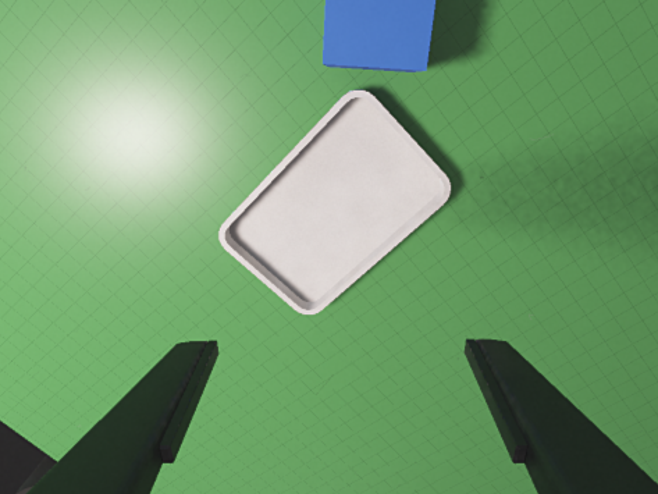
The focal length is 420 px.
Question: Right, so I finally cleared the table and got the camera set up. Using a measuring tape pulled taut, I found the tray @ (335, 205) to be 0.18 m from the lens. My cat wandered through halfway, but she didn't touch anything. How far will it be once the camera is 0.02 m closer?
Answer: 0.16 m

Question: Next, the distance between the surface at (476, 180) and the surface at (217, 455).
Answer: roughly 0.202 m

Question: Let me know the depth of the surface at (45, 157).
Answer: roughly 0.181 m

